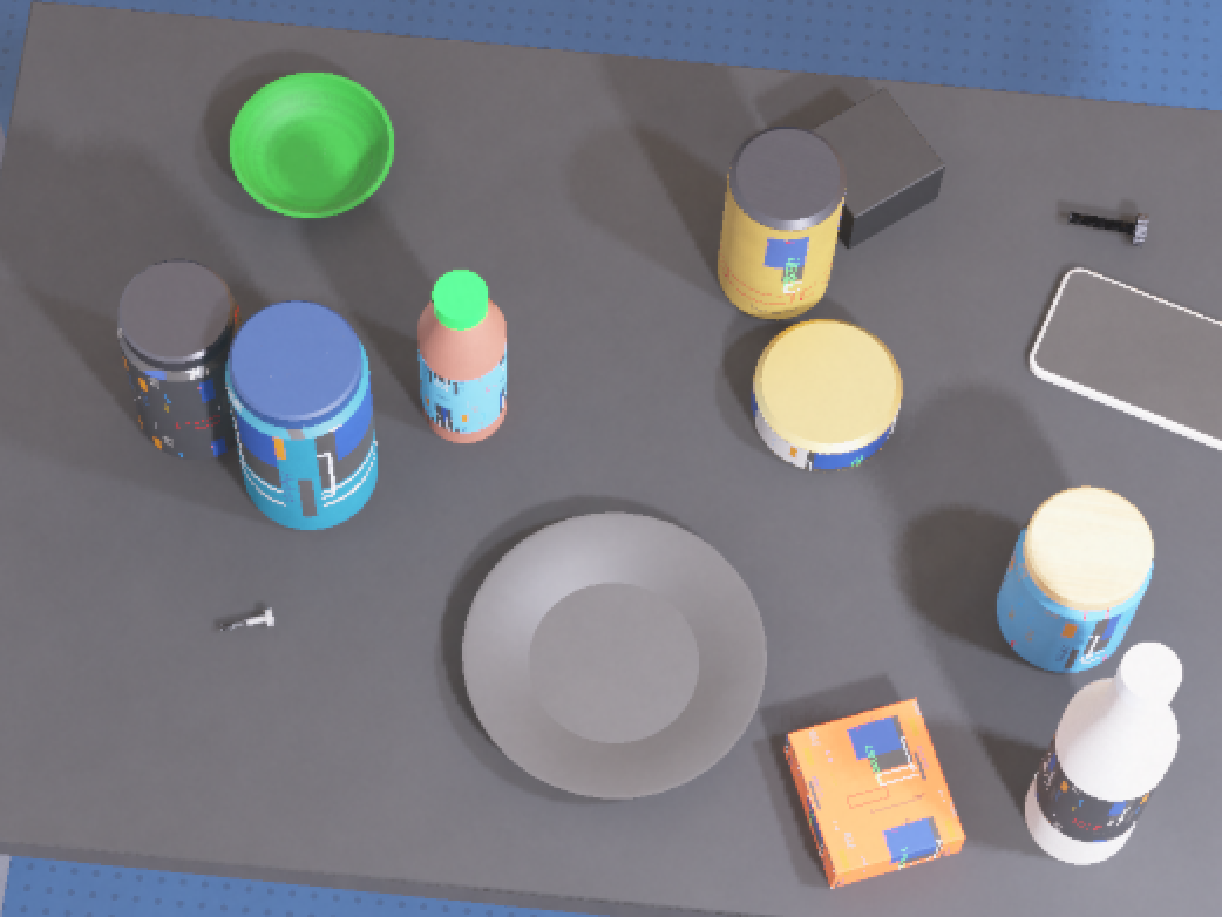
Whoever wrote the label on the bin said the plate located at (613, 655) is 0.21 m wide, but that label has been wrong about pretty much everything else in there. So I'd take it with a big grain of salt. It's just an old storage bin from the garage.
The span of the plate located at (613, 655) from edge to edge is 0.17 m.
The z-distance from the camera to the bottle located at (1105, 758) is 1.71 m.
